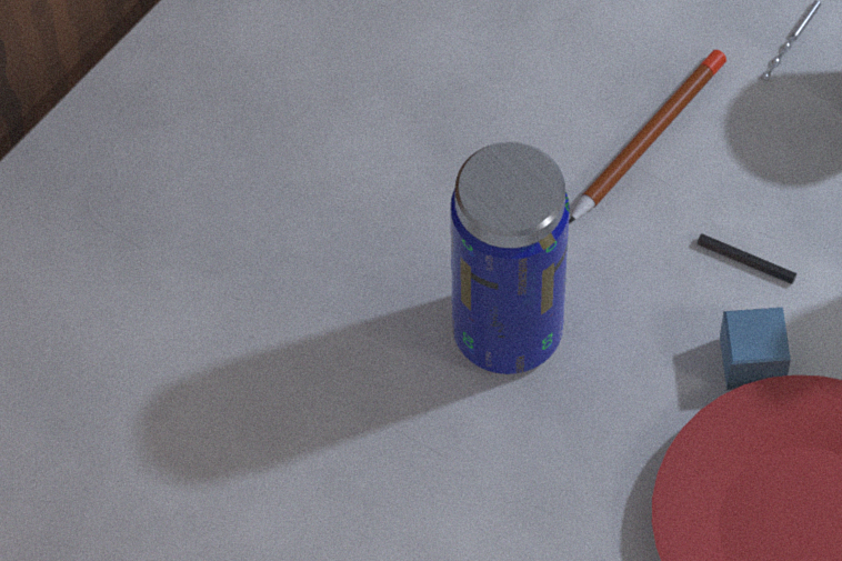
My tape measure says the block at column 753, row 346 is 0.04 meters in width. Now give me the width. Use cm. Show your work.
Real size ≈ 4.0 cm (as stated)
So the width is 4.0 cm.
